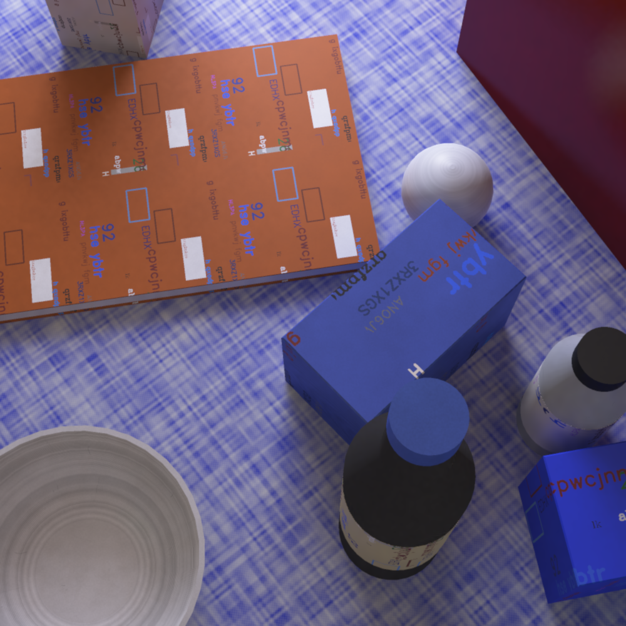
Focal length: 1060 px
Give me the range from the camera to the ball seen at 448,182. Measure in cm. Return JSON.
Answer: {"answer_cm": 63}
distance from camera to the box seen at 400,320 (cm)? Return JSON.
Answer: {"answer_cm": 57.5}
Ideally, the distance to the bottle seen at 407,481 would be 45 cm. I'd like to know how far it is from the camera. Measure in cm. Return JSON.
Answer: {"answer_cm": 43.2}
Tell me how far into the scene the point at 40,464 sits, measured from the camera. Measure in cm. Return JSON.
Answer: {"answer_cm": 59.4}
